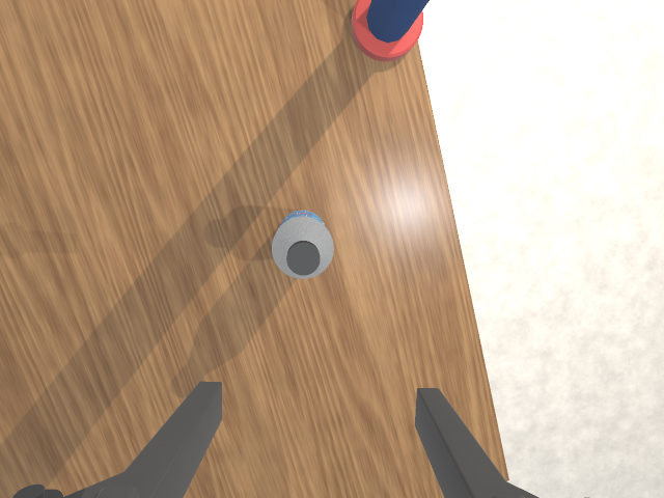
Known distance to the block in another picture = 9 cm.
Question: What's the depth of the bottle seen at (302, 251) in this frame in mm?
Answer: About 342 millimeters.

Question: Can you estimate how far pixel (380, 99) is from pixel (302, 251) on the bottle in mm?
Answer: About 280 millimeters.

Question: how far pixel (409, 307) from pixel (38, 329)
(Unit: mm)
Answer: About 515 millimeters.

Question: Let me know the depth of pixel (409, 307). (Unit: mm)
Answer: About 563 millimeters.

